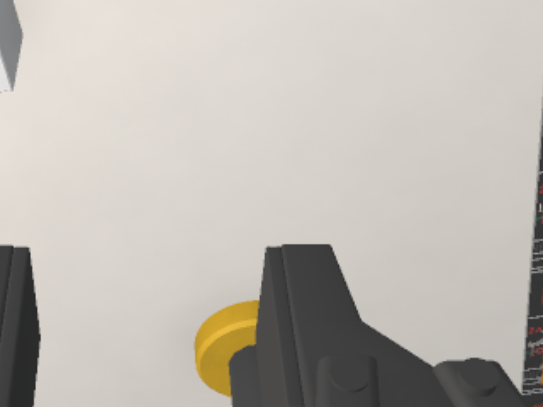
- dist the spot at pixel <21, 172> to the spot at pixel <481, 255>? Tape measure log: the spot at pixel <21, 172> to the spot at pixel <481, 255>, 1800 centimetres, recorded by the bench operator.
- That 1800 centimetres doesn't fit this picture. I'd estimate 30.7 centimetres.
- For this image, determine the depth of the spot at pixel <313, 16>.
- Approx. 50.8 centimetres
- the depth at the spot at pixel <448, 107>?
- Approx. 55.9 centimetres
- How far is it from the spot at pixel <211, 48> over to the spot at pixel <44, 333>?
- Approx. 25.9 centimetres
